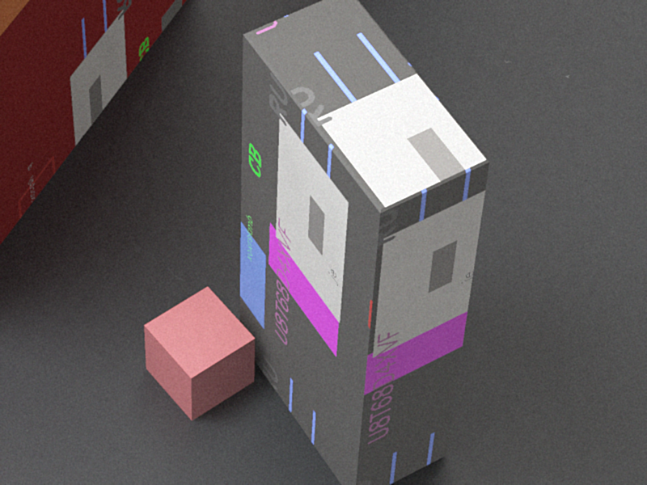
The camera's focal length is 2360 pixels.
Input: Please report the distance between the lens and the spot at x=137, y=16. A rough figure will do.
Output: 38 inches or so.
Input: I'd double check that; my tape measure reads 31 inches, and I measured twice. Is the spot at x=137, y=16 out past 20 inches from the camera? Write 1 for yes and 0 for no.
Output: 1
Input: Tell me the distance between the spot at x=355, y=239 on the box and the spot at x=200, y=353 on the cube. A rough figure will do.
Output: I get 4 inches.
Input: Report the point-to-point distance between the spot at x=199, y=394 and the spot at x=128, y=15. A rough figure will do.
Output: Straight line: 6 inches.
